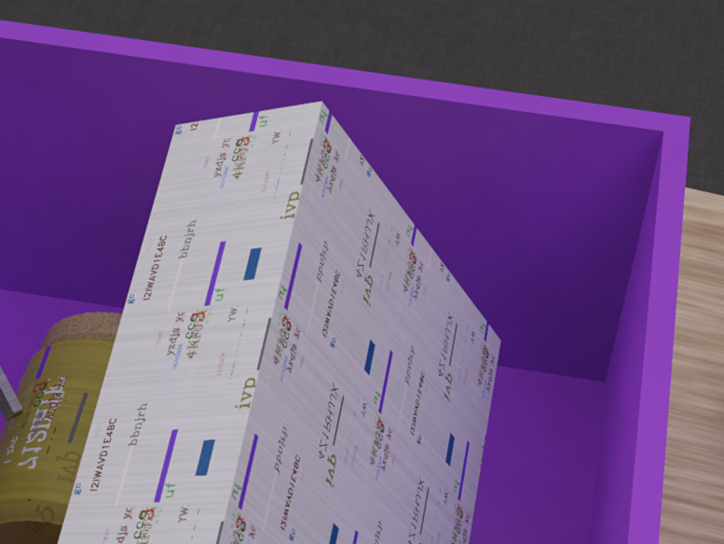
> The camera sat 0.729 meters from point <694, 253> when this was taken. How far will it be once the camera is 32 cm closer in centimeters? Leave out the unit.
40.9
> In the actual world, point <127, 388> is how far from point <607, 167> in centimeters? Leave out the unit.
19.9
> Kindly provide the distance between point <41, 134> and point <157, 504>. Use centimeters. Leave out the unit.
21.8
